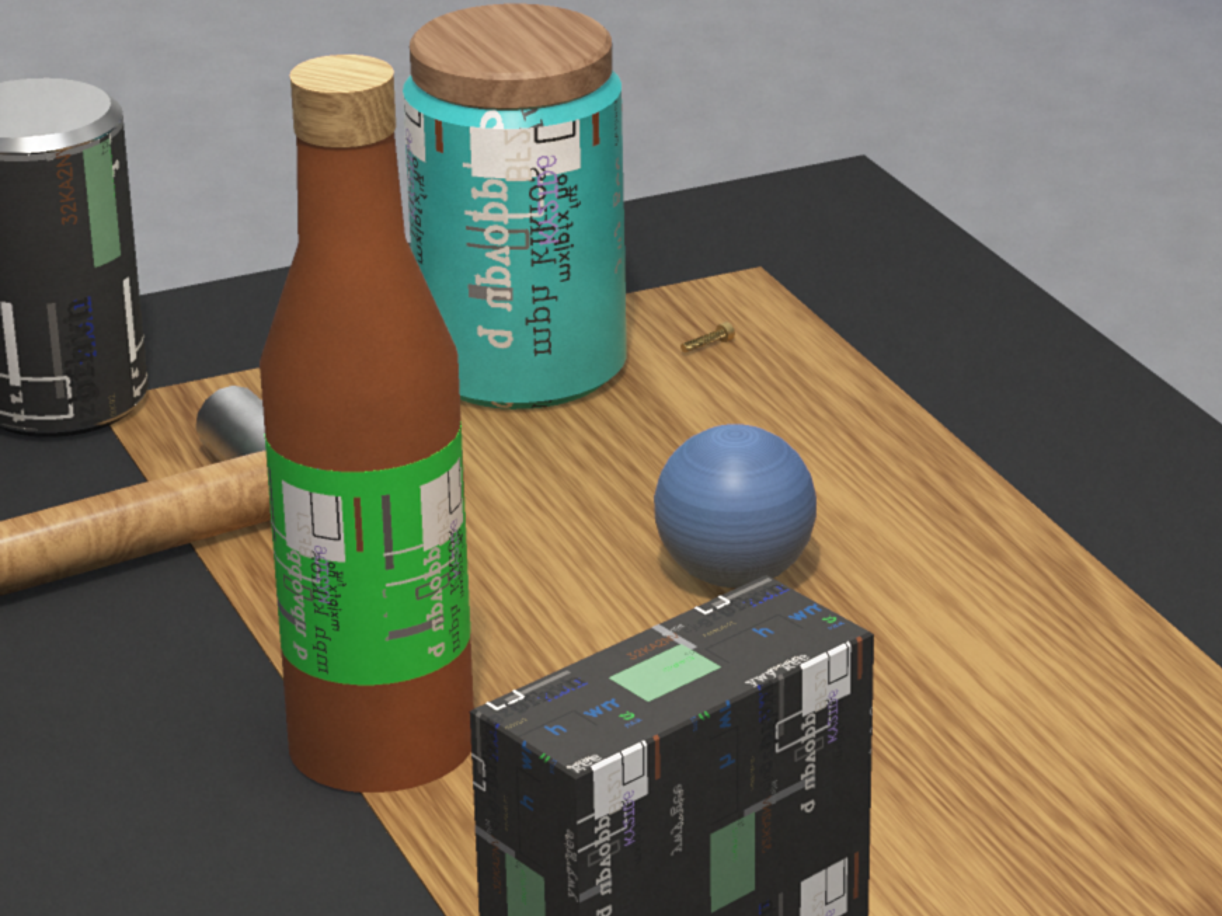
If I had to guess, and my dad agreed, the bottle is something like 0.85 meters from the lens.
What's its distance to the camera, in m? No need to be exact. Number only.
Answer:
1.02
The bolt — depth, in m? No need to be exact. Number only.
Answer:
1.36
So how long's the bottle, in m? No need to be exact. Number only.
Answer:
0.24
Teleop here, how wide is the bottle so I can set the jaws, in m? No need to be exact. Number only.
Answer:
0.06
